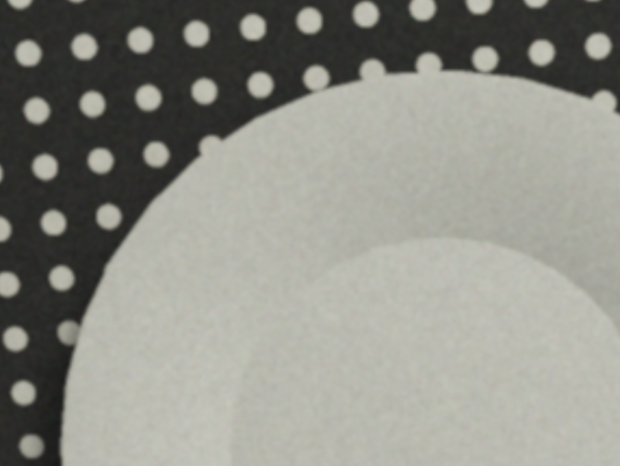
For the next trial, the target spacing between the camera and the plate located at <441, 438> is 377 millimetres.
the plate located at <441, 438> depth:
310 millimetres
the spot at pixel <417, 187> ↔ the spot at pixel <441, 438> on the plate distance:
92 millimetres
